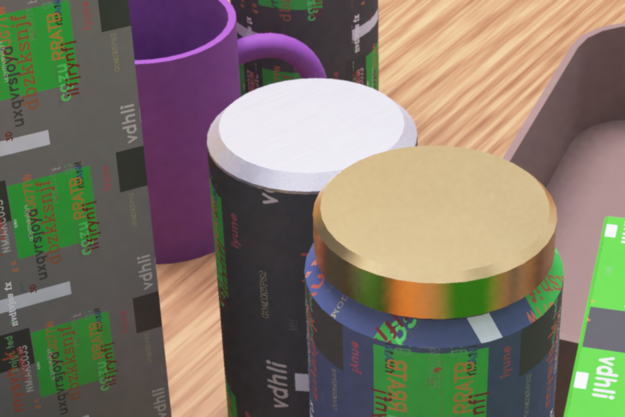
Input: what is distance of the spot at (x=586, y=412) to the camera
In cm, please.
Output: 29.2
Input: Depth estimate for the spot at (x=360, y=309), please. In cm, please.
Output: 40
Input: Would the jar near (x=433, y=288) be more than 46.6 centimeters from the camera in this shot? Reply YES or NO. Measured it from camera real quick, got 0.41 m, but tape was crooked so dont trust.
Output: NO
